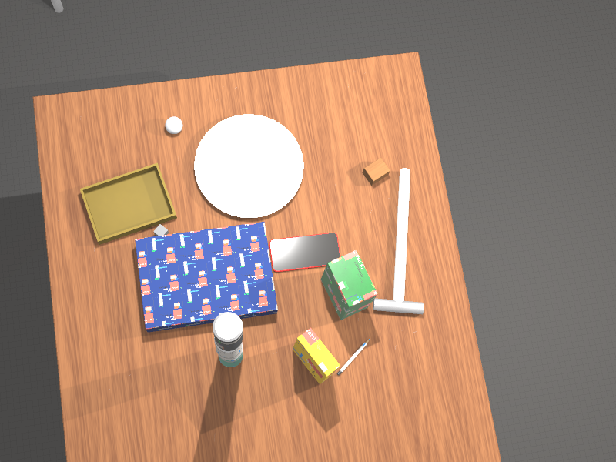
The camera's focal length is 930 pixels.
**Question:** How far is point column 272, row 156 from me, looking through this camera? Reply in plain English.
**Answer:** The depth is 2.14 m.

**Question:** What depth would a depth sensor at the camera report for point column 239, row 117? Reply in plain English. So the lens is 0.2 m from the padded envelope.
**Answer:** I'd estimate 2.15 m.

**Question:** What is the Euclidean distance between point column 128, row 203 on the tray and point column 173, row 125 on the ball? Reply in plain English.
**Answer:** Somewhere around 0.2 m.

